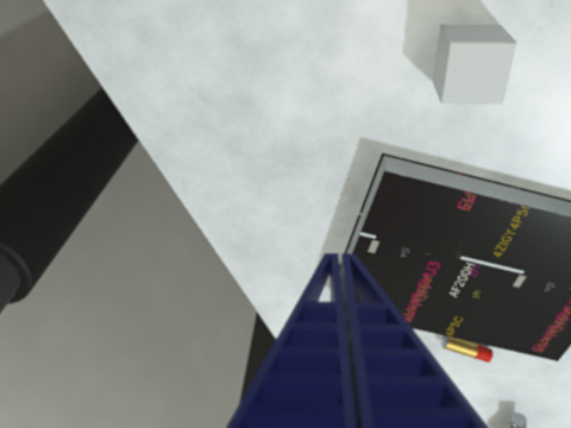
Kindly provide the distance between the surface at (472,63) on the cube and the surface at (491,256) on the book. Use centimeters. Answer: 17 centimetres.
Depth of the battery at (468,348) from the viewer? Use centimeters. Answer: 51 centimetres.
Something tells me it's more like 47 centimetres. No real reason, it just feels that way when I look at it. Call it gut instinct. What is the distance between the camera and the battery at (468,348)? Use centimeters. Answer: 51 centimetres.
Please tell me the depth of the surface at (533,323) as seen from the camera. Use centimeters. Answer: 46 centimetres.
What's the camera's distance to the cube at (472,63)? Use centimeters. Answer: 33 centimetres.
